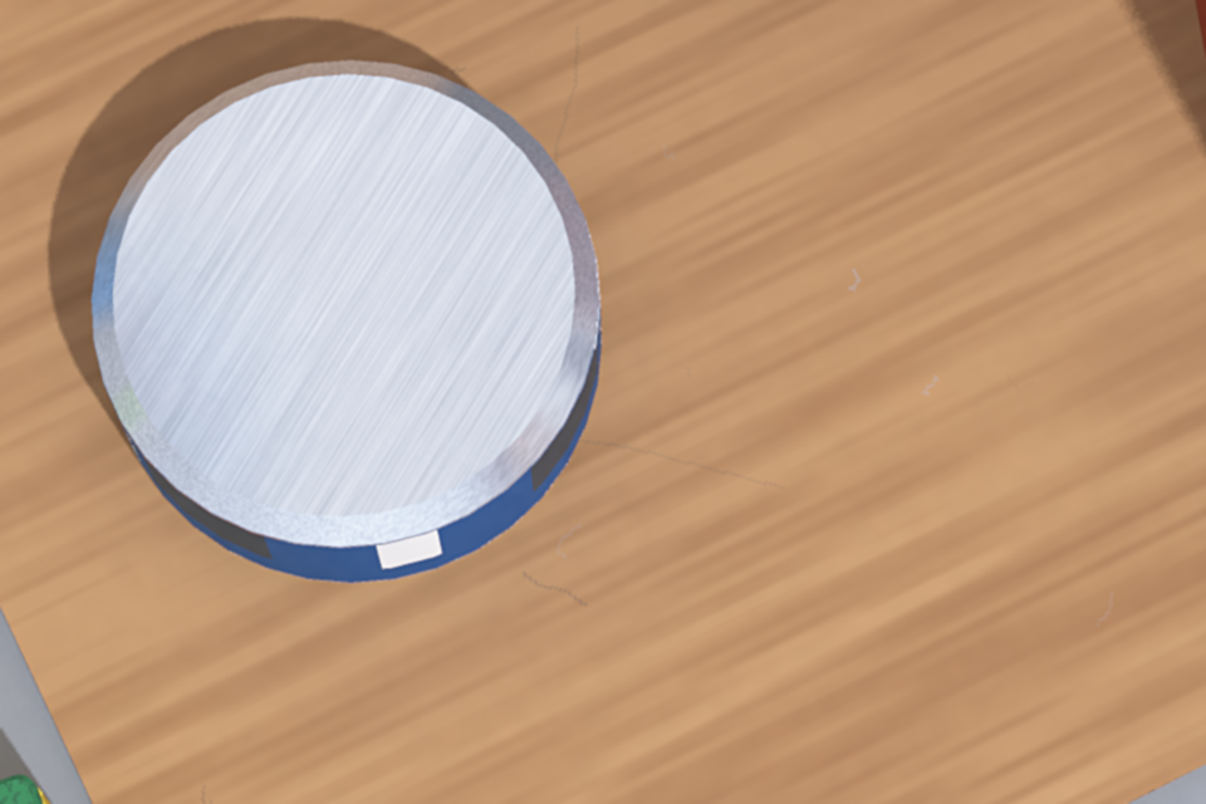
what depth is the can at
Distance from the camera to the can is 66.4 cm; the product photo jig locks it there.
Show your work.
Depth = 66.4 cm (as stated)
So the depth is 66.4 cm.
